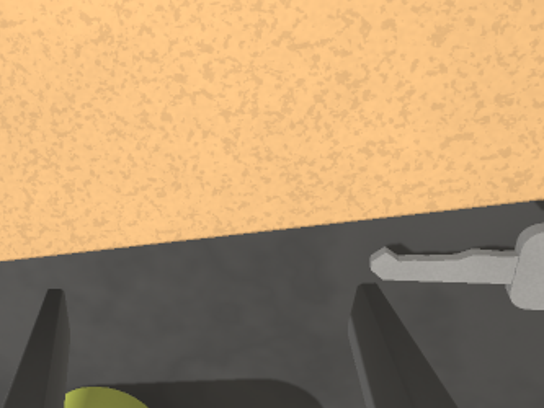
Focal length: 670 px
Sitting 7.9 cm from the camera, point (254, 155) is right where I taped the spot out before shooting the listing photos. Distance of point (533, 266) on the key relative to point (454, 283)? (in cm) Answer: 1.6
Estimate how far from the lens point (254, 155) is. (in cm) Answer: 7.9
